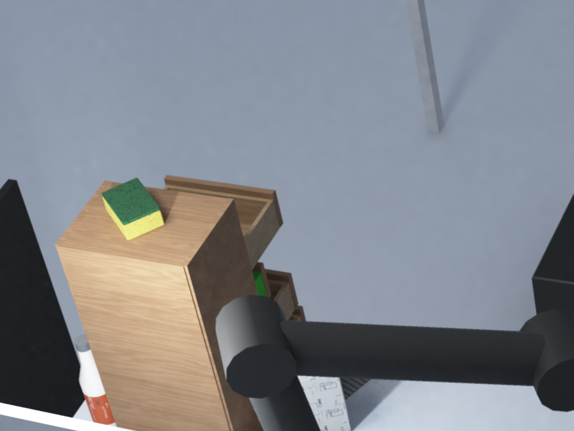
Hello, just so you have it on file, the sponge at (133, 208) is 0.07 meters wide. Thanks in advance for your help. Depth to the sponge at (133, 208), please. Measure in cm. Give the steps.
Real size ≈ 7.0 cm (given)
Opposite edges: (112, 217), (153, 199)
Size in pixels = √((153 - 112)² + (217 - 199)²) = 45 px
Focal length ≈ 1850 px
Depth = focal length × real size / size in pixels = 1850 × 7.0 / 45 = 287.8 cm
